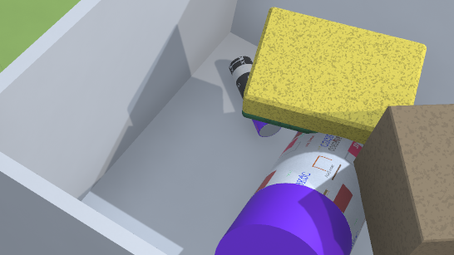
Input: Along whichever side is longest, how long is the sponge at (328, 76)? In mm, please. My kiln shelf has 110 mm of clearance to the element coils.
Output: 89 mm
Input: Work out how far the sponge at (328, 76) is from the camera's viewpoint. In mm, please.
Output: 412 mm
